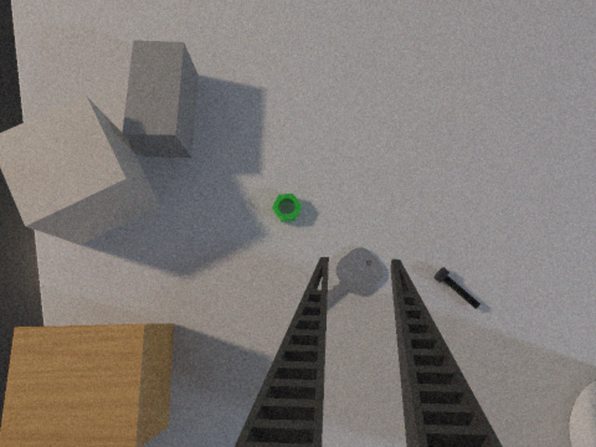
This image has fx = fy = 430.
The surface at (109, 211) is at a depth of 254 millimetres.
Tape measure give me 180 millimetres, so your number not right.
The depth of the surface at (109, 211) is 180 millimetres.
